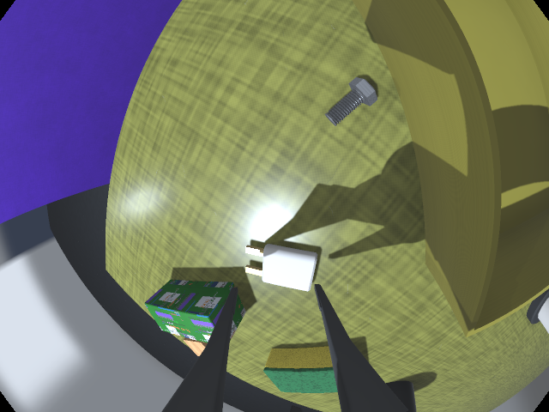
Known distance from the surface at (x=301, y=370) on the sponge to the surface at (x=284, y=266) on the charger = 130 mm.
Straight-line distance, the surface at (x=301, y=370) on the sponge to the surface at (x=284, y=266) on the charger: 130 mm.
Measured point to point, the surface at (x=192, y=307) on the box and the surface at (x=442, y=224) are 208 mm apart.
